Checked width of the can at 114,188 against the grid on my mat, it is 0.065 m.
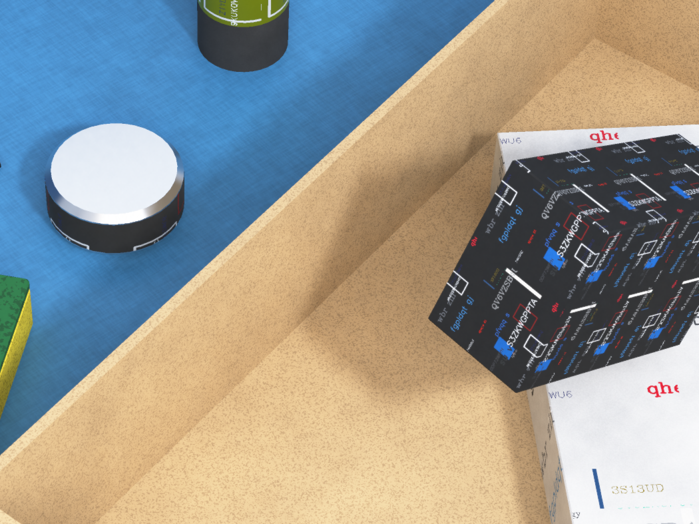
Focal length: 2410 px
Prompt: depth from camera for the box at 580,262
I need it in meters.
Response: around 0.923 m

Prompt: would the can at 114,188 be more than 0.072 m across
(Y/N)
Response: N

